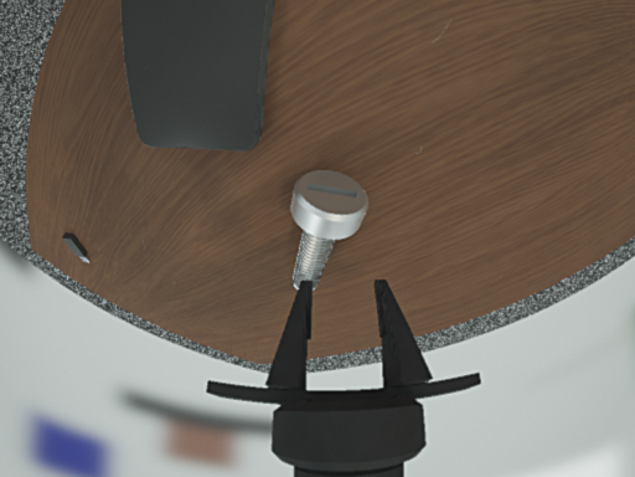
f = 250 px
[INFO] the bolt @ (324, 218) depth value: 0.11 m
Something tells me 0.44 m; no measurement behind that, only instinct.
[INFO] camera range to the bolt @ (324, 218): 0.11 m
